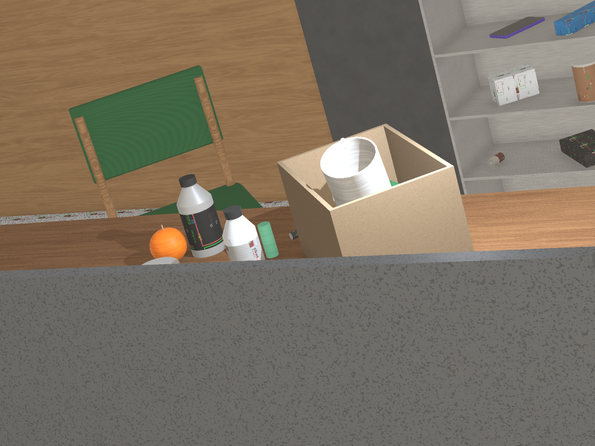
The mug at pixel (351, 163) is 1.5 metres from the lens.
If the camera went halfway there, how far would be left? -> 0.75 metres
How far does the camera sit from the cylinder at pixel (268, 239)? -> 1.64 metres
